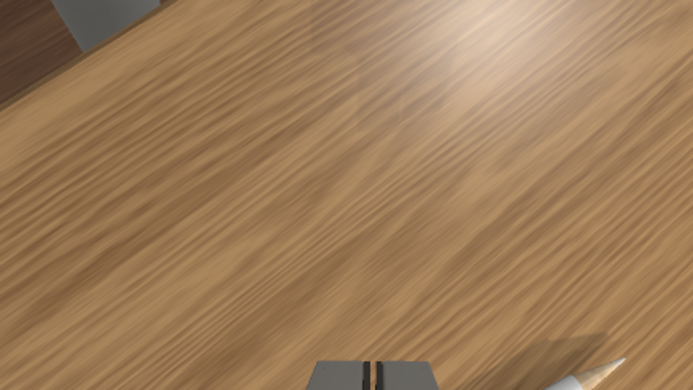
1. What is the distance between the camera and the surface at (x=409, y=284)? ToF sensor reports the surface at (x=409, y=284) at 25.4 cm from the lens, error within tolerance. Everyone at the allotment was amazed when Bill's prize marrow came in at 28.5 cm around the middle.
25.4 cm.
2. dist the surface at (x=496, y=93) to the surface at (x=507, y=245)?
I get 6 cm.
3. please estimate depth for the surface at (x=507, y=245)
Depth: 26.4 cm.
